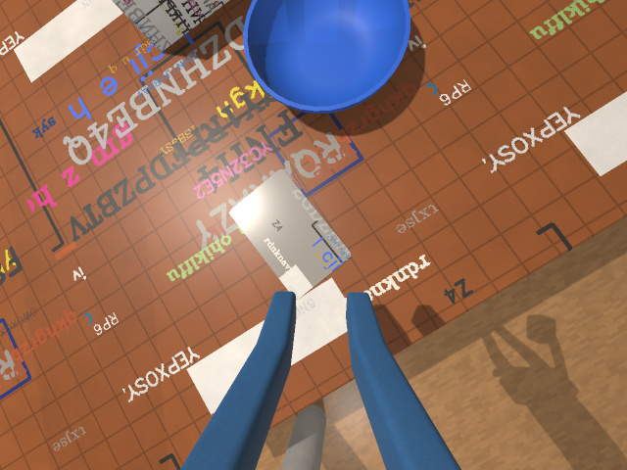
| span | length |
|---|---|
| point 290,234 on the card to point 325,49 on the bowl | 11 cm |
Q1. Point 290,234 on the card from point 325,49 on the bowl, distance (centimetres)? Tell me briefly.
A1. From what you told me, 11 cm.

